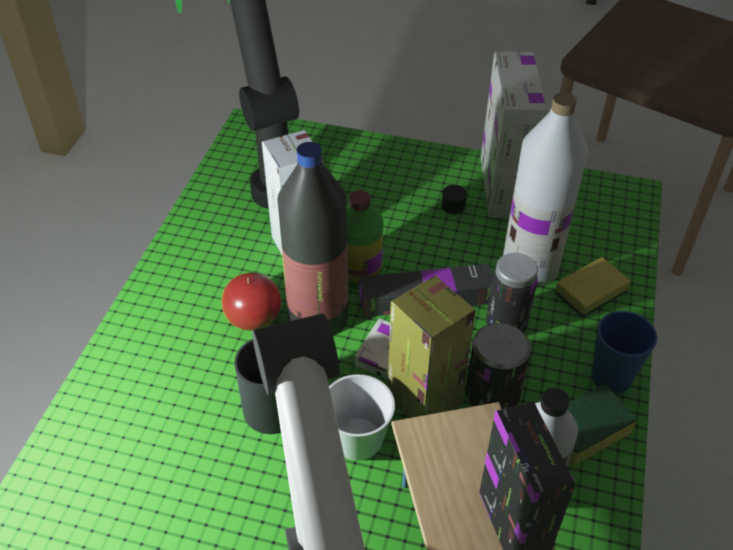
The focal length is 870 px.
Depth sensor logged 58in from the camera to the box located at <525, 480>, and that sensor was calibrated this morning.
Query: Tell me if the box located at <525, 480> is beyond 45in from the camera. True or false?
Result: true
